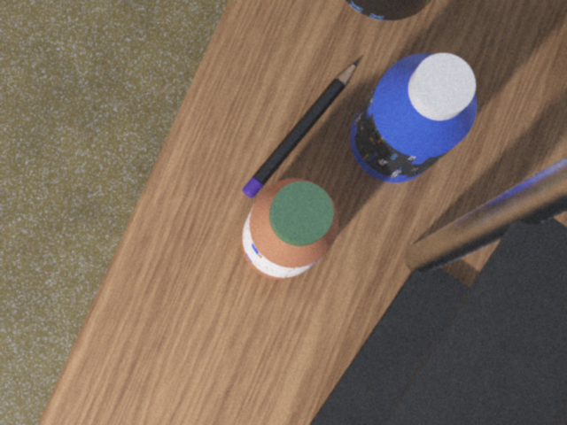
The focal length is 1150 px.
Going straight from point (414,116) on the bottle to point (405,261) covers 0.121 m.
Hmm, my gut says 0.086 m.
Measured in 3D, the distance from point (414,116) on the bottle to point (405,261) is 0.121 m.
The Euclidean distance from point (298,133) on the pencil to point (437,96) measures 0.128 m.
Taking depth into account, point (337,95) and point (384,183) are 0.058 m apart.
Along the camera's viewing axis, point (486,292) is 0.452 m out.
